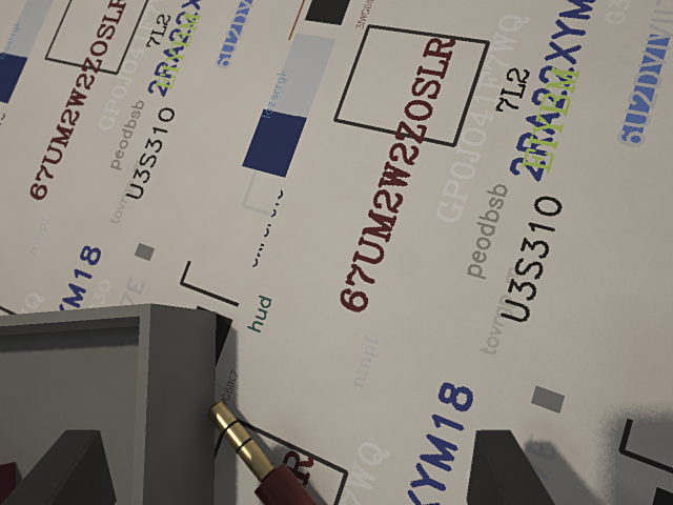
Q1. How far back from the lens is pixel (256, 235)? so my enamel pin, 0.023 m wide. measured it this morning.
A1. 0.171 m

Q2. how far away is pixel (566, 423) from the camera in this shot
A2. 0.132 m

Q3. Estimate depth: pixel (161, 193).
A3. 0.186 m

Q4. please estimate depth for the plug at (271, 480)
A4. 0.14 m

